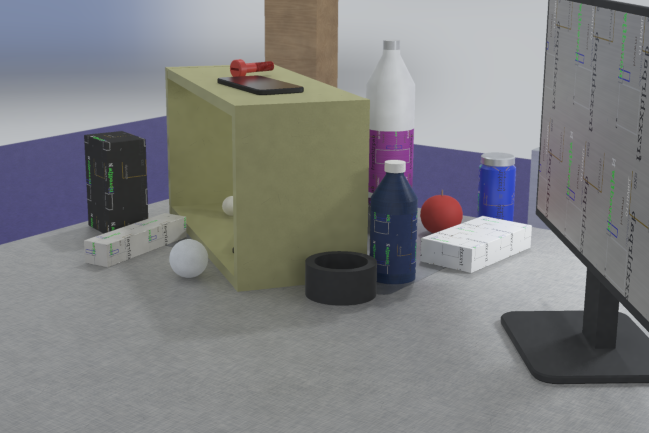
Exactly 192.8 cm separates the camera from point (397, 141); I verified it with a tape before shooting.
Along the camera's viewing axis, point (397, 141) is 192.8 cm out.
